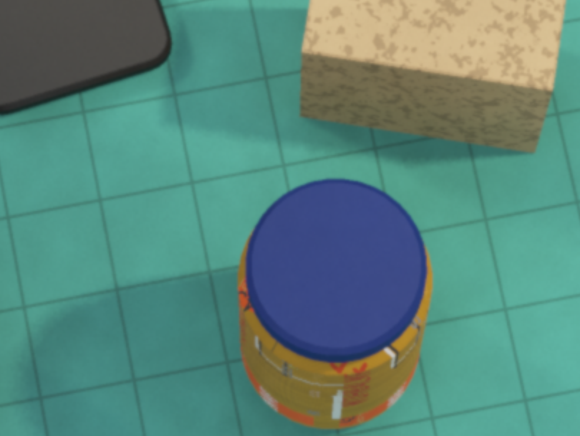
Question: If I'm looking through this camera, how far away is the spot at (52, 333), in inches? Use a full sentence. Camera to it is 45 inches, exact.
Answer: The distance between the lens and the spot at (52, 333) is 45 inches.

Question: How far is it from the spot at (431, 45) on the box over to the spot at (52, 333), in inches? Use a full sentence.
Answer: A straight line from the spot at (431, 45) on the box to the spot at (52, 333) would be 6.8 inches long.

